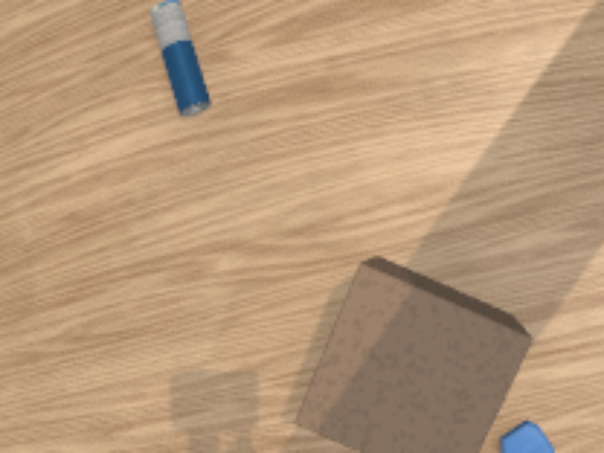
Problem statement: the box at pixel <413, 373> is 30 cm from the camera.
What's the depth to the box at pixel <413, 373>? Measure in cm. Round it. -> 30
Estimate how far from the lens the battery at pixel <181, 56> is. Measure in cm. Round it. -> 40
